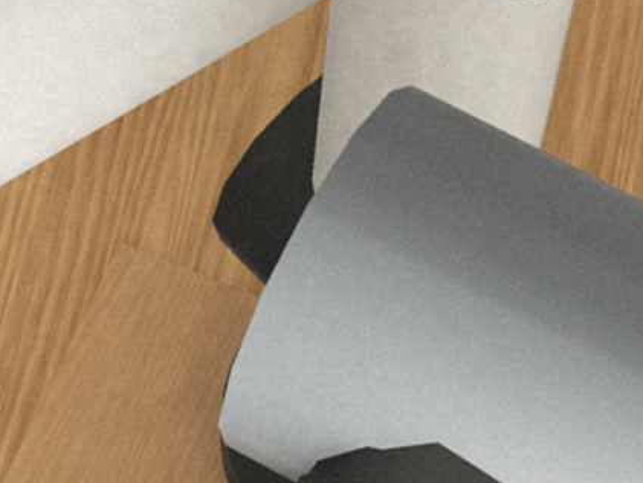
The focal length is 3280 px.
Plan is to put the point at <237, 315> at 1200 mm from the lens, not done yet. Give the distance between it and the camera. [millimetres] 1451
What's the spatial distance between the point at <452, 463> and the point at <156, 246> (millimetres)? 727
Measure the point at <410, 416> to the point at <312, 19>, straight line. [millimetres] 789
